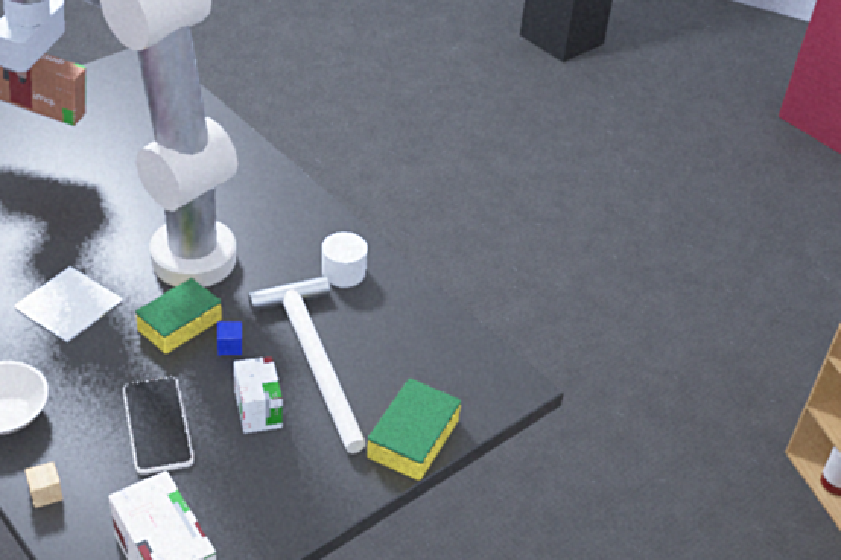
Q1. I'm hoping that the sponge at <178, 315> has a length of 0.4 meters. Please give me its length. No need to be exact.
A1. 0.1 meters

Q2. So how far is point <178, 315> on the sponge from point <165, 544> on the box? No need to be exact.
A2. 0.4 meters

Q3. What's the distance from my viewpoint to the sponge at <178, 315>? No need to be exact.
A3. 1.7 meters

